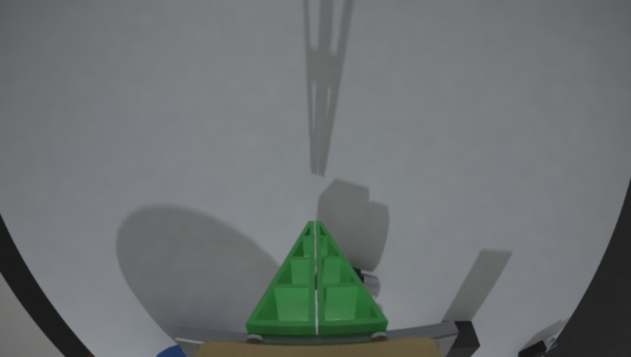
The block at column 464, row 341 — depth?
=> 161 mm.
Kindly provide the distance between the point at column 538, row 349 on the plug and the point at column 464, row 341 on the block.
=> 141 mm.
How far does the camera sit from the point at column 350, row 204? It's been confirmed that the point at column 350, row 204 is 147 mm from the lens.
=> 147 mm.
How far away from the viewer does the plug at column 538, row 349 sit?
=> 188 mm.
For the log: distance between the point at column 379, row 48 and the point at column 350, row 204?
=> 80 mm.
